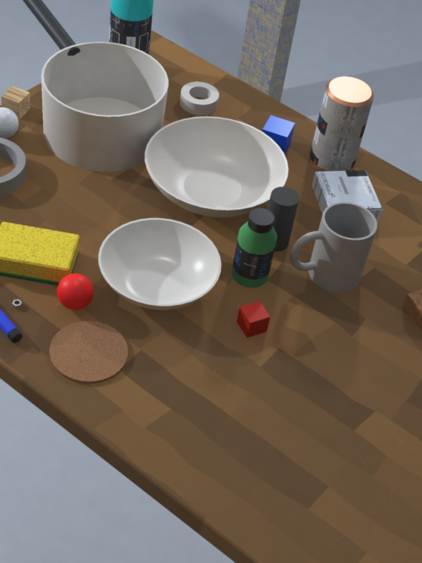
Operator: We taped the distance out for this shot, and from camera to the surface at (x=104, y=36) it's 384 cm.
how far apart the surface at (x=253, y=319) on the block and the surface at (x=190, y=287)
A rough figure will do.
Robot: 12 cm
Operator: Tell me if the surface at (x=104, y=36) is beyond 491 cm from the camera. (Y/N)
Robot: N
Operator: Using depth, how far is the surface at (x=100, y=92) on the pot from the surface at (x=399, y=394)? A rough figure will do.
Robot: 75 cm
